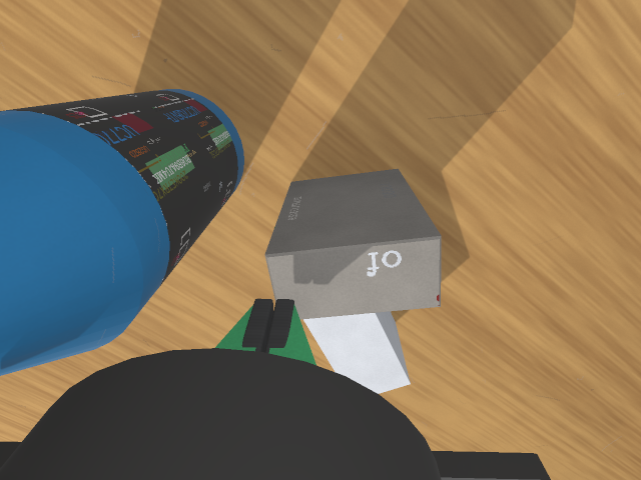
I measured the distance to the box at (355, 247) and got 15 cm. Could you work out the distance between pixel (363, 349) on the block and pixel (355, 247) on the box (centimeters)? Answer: 10.7
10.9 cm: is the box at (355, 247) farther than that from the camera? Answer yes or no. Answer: yes
